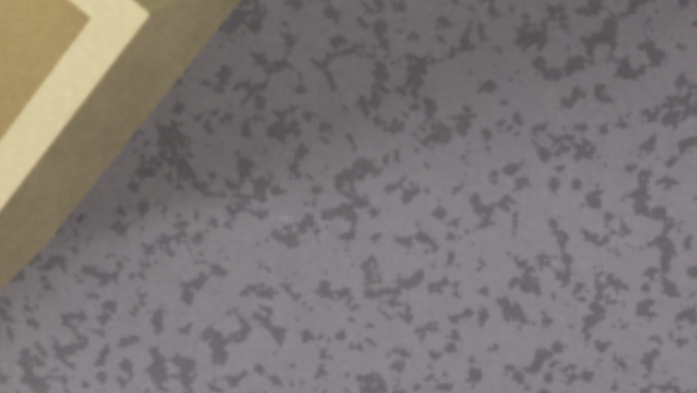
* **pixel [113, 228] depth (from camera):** 18.6cm.
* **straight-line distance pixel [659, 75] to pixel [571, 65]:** 1.6cm.
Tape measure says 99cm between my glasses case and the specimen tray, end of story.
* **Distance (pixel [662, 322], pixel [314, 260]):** 6.9cm.
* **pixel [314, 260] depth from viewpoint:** 18.4cm.
